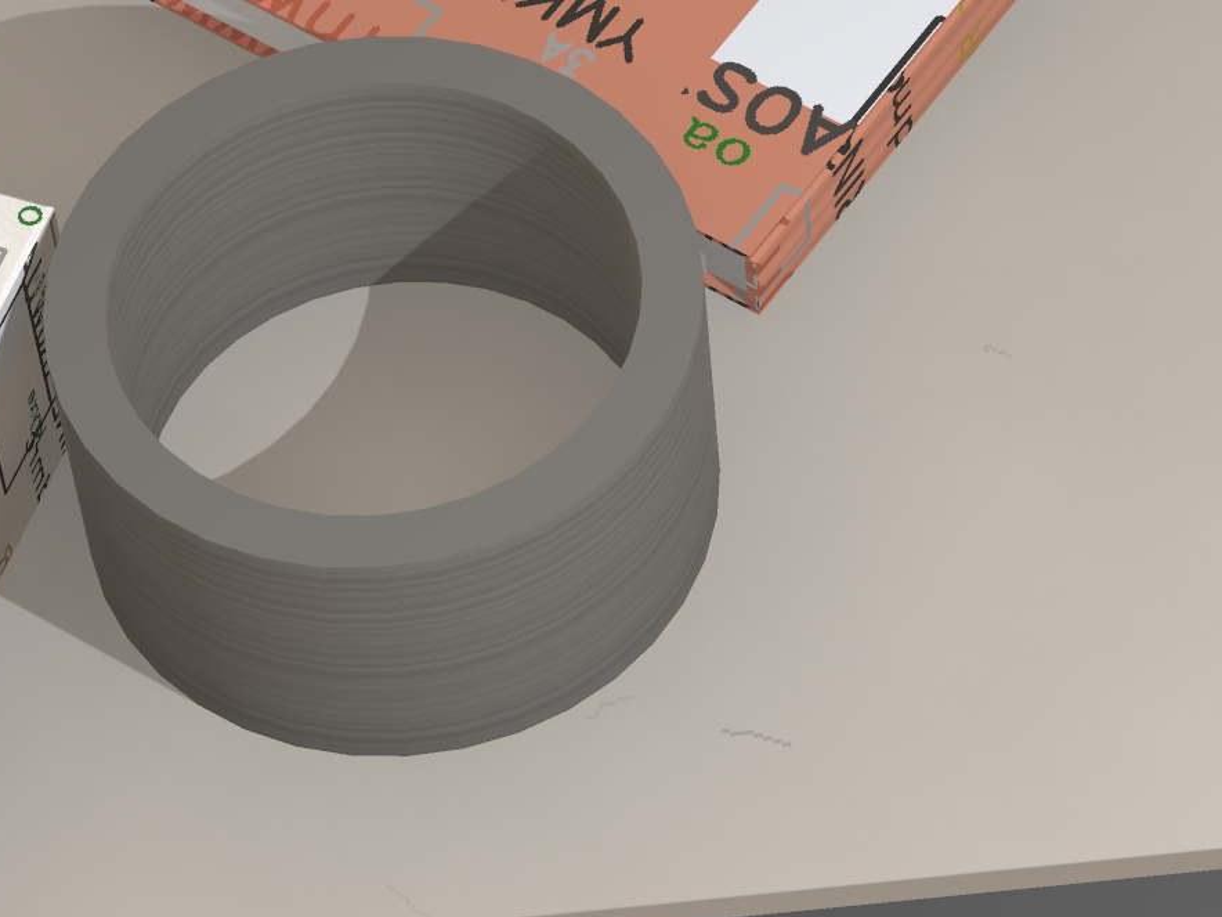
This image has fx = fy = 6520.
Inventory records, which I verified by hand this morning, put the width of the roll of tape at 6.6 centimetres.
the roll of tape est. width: 6.6 centimetres.
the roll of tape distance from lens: 70.2 centimetres.
